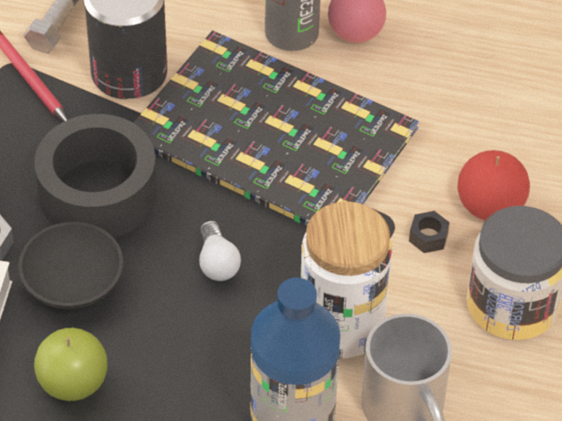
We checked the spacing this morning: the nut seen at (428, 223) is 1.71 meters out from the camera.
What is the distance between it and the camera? 1.71 meters
